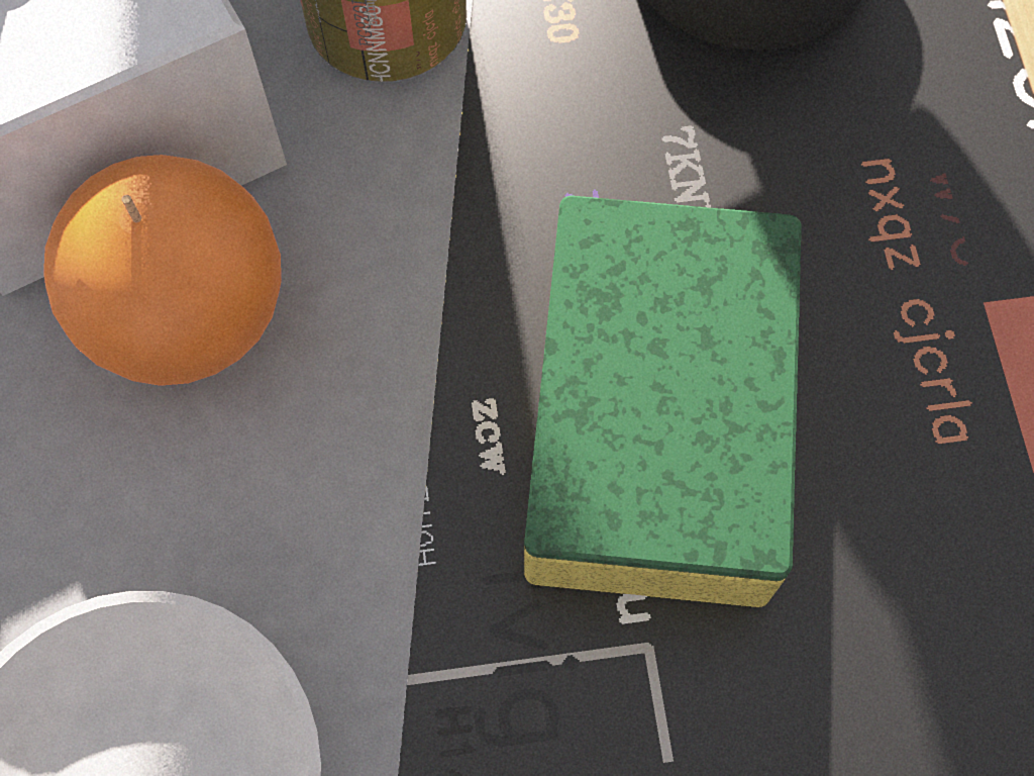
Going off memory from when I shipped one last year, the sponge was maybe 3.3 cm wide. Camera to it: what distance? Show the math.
Real span ≈ 6.8 cm
Edges: (540, 389), (795, 412)
Apparent span = √((795 − 540)² + (412 − 389)²) = 256 px
Focal length ≈ 1340 px
Depth = focal length × real span ÷ apparent span = 1340 × 6.8 ÷ 256 = 35.6 cm
